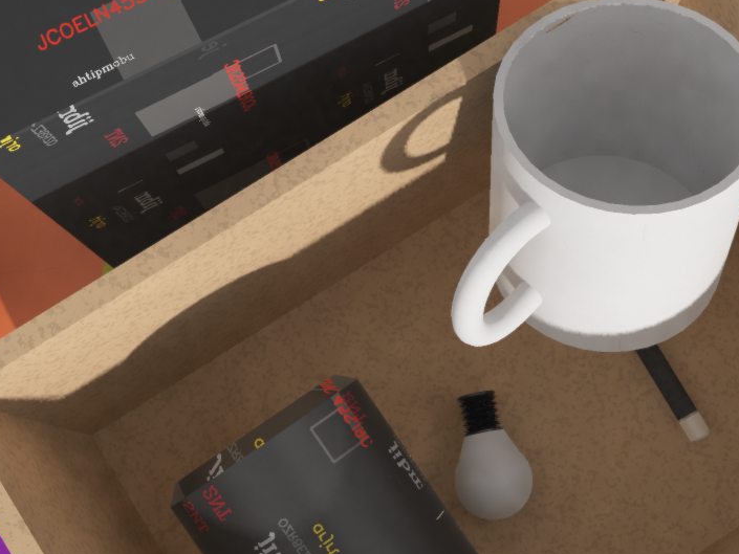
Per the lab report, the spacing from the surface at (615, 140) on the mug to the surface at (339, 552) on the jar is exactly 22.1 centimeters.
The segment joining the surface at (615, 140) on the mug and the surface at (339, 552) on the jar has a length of 22.1 centimeters.
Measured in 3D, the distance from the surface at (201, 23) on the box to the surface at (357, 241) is 20.2 centimeters.
